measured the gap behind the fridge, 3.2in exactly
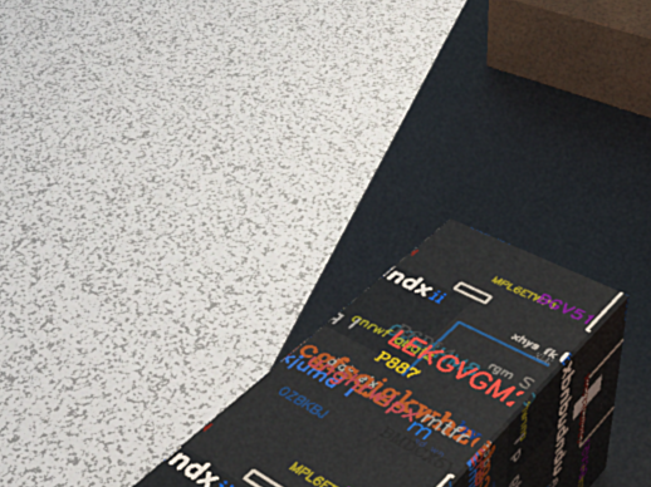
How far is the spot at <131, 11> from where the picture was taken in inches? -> 82.6in, roughly.
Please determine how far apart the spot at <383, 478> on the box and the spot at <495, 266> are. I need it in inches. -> About 3.2in.
